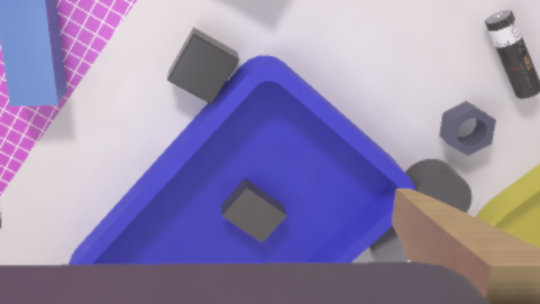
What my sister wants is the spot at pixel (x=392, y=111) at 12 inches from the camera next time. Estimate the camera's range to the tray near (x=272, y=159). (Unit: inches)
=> 13.9 inches
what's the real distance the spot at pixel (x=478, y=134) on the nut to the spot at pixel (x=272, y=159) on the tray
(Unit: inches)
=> 4.8 inches
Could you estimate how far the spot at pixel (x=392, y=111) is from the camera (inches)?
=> 13.9 inches
